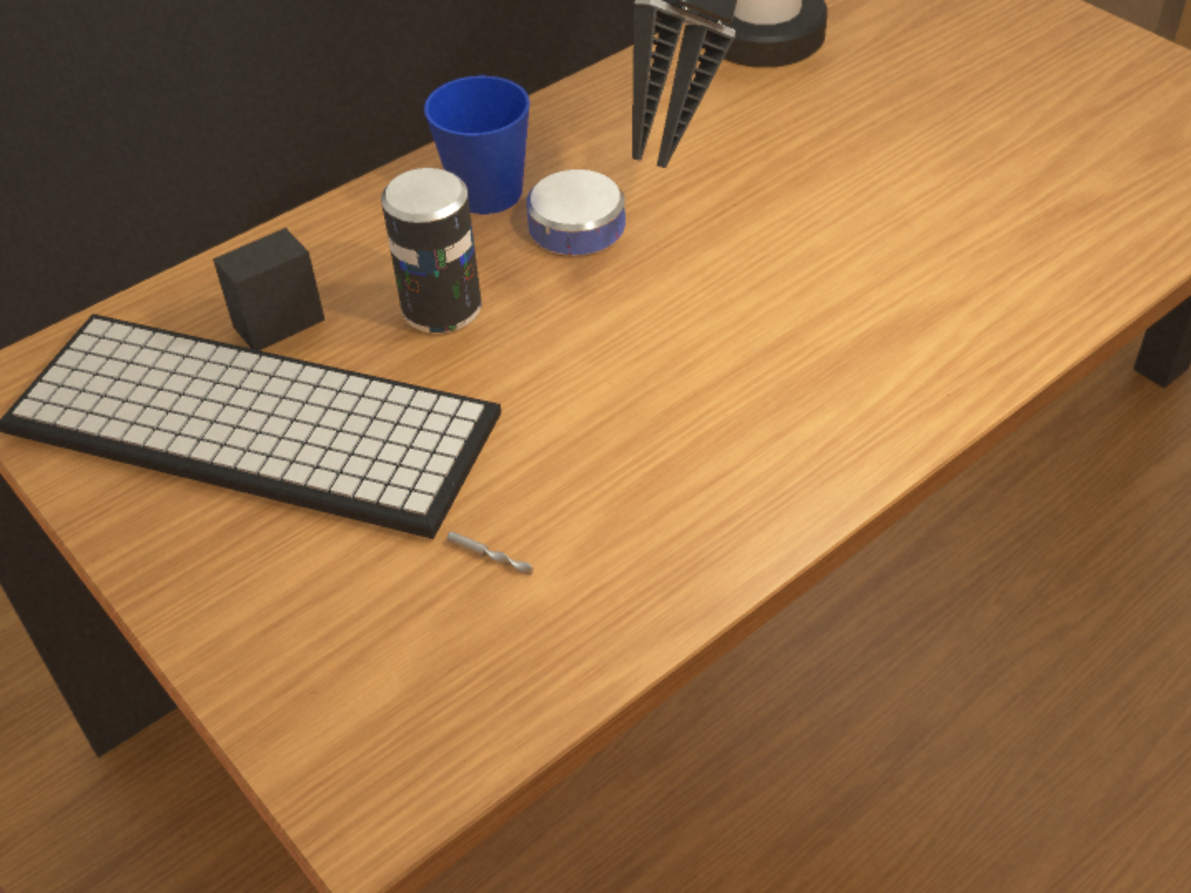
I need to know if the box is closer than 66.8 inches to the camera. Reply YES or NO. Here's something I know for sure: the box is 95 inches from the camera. NO.
